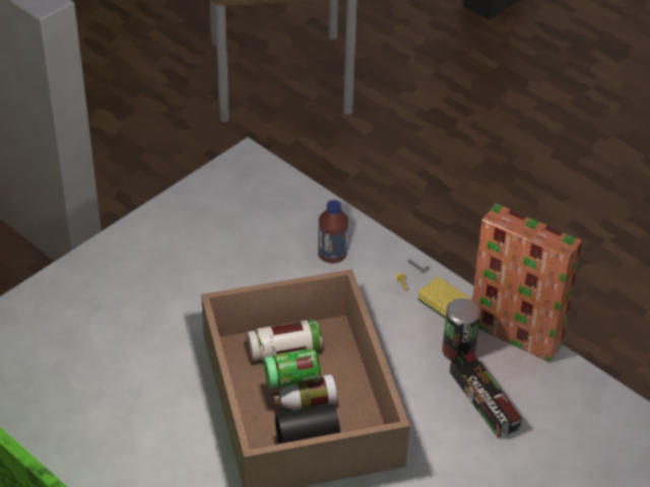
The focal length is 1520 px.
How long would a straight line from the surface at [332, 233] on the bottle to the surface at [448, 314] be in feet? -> 1.1 feet
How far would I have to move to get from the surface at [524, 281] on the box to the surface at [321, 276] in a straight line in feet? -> 1.3 feet
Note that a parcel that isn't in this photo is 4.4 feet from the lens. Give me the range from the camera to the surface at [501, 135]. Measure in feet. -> 15.1 feet
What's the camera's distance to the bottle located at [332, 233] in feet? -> 10.1 feet
